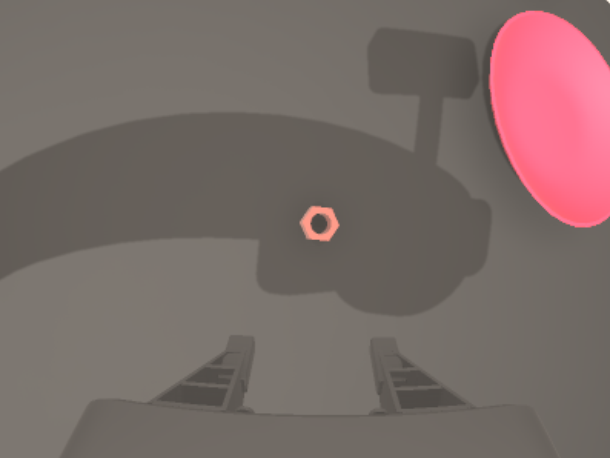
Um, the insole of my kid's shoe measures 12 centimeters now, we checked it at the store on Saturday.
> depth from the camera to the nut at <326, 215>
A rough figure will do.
Roughly 23 centimeters.
